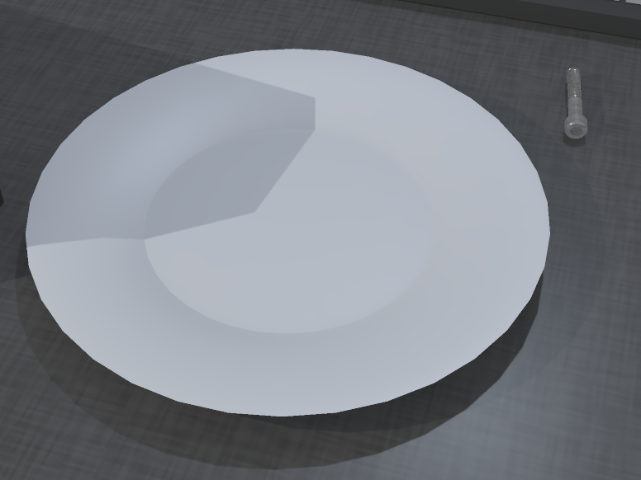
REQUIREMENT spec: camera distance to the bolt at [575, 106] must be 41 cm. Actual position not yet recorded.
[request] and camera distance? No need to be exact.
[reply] 45 cm, roughly.
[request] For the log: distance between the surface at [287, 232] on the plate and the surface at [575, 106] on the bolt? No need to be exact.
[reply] It's about 14 cm.
